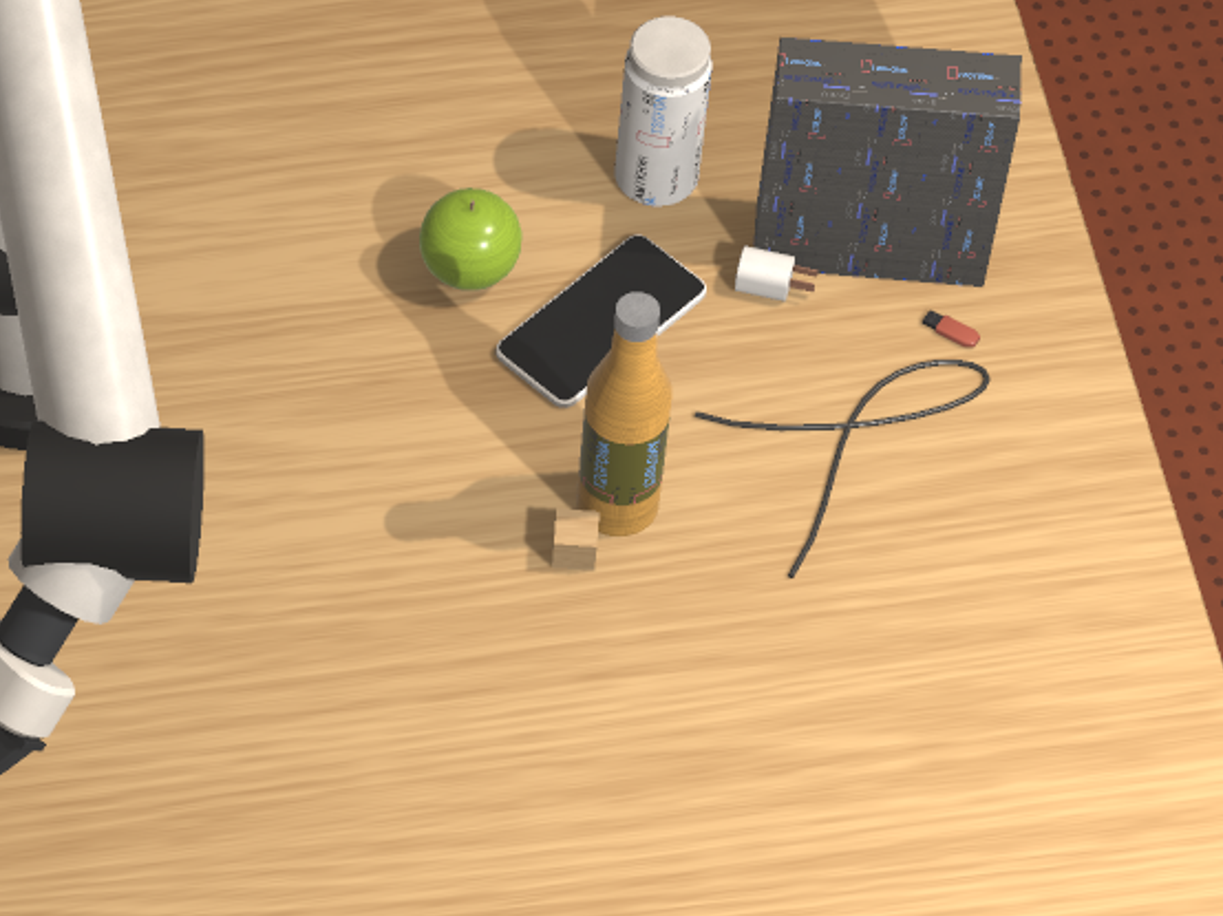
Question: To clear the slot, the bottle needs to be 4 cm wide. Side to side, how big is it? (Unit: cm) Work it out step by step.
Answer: Depth ~ 299.4 cm
Endpoints: (586, 409), (667, 418)
Size in pixels = sqrt((667 - 586)**2 + (418 - 409)**2) = 81 px
Focal length ~ 4300 px
Physical size = depth * size in pixels / focal length = 299.4 * 81 / 4300 = 5.6 cm
